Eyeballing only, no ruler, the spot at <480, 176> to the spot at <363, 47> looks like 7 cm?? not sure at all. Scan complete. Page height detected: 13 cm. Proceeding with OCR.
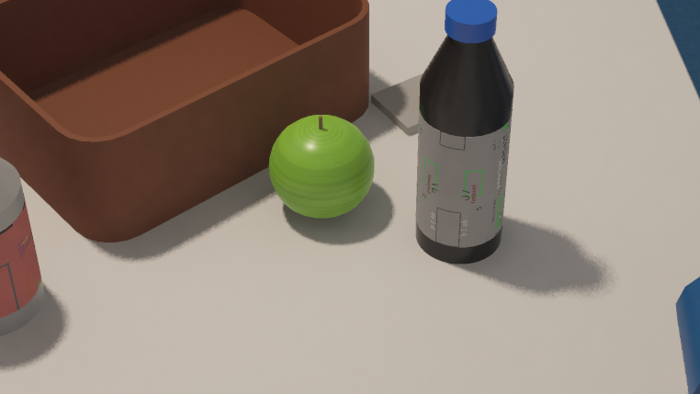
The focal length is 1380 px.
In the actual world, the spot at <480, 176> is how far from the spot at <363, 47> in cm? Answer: Roughly 17 cm.
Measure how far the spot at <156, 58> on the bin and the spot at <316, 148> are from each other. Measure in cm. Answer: Somewhere around 23 cm.
